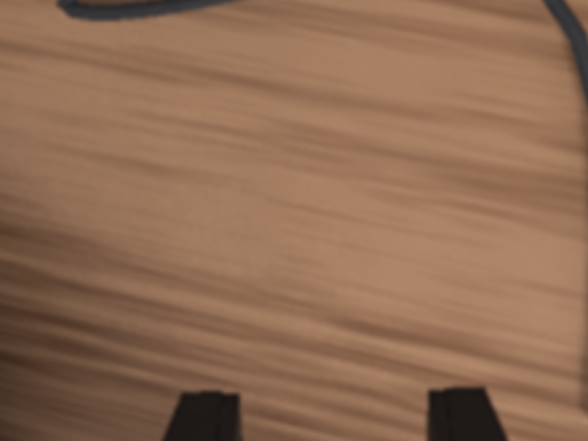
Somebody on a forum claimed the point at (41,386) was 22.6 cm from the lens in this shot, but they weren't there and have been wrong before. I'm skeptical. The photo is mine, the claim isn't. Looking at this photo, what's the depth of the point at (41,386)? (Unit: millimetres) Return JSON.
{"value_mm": 288}
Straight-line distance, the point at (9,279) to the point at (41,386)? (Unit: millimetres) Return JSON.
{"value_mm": 30}
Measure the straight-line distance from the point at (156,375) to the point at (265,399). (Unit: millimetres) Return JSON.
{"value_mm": 29}
